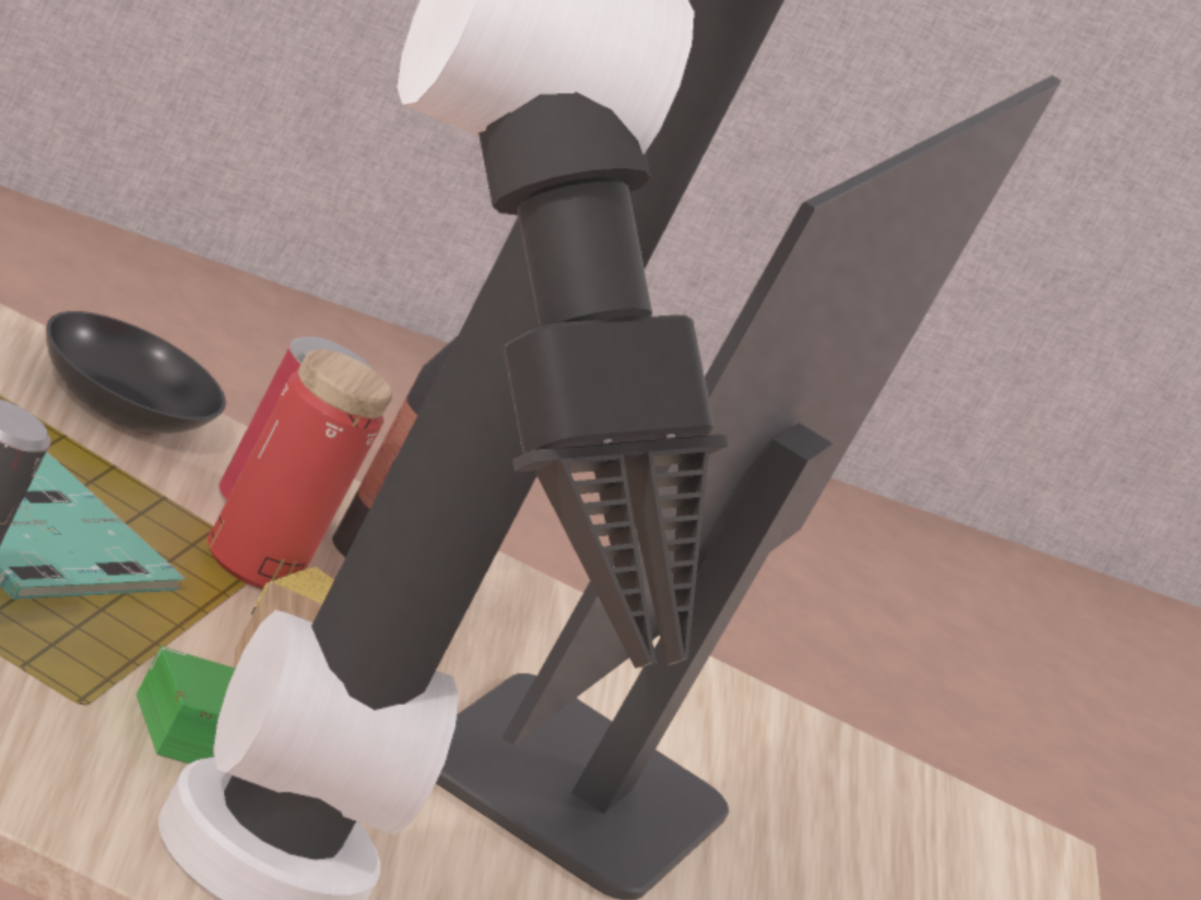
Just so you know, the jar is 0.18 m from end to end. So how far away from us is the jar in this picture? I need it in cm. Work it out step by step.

Physical size ≈ 18.0 cm (from the question)
Opposite edges: (241, 581), (357, 361)
Apparent size = sqrt((357 - 241)^2 + (581 - 361)^2) = 249 px
Focal length ≈ 4240 px
Distance from the camera = focal length * physical size / apparent size = 4240 * 18.0 / 249 = 306.5 cm
